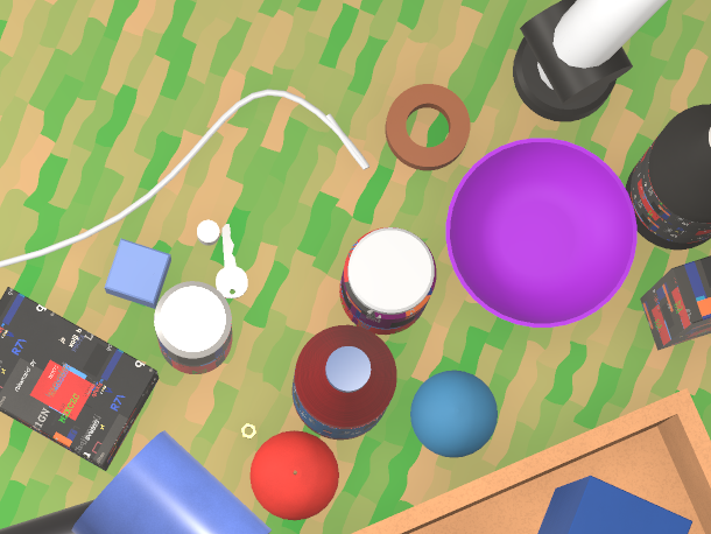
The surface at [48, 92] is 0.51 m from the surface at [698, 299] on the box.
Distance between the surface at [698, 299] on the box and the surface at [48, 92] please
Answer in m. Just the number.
0.51

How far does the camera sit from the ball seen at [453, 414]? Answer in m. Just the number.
2.43

